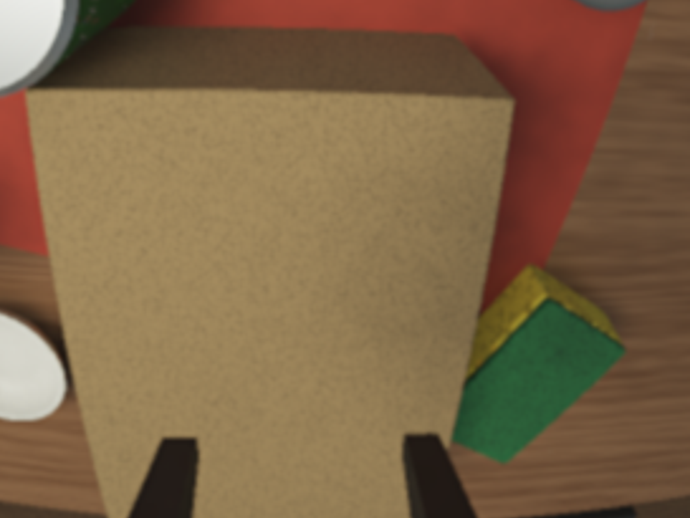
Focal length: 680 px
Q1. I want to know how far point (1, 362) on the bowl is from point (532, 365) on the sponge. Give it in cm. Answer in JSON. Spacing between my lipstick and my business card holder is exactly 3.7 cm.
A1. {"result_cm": 32}

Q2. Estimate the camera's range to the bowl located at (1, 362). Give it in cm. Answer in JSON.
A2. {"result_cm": 39}

